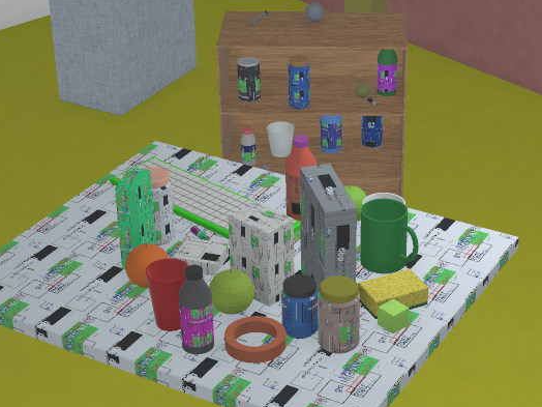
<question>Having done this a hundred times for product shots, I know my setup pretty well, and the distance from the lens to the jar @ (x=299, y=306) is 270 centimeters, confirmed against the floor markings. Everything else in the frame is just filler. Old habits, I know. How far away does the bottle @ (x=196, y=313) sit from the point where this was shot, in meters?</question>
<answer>2.66</answer>
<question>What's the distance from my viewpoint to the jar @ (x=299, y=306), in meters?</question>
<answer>2.7</answer>
